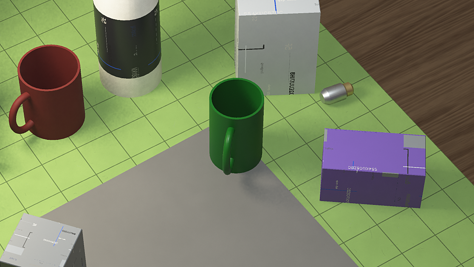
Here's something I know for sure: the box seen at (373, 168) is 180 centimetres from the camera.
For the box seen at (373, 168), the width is 12 centimetres.
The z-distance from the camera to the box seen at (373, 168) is 180 centimetres.
